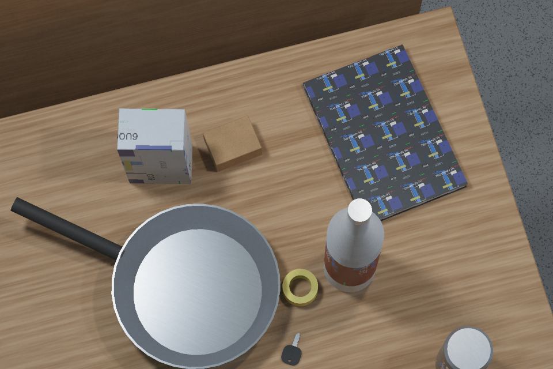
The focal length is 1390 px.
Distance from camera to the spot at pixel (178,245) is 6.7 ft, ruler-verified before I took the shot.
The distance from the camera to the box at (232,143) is 6.7 ft.
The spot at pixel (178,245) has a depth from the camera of 6.7 ft.
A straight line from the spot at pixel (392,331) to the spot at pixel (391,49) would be 1.4 ft long.
